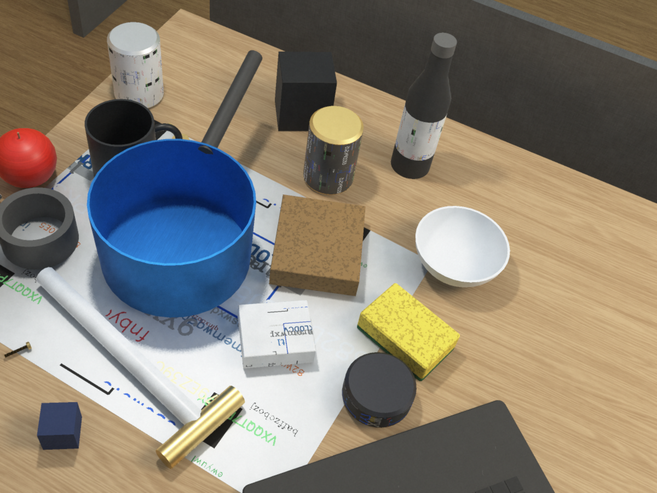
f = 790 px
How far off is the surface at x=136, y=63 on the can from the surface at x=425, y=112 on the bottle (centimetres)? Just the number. 41.5
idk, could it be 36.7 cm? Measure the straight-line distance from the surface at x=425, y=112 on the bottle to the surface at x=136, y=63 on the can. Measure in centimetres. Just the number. 41.5
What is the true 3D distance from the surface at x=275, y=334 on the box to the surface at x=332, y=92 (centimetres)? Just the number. 39.2
